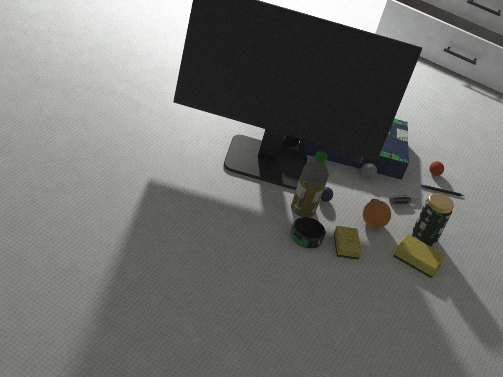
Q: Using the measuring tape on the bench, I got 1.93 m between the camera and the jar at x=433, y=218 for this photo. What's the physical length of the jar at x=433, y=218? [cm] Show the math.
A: Distance from the camera ≈ 193.0 cm (your figure)
Opposite edges: (421, 241), (444, 195)
Apparent span = √((444 − 421)² + (241 − 195)²) = 51 px
Focal length ≈ 820 px
Physical span = distance from the camera × apparent span / focal length = 193.0 × 51 / 820 = 12.0 cm
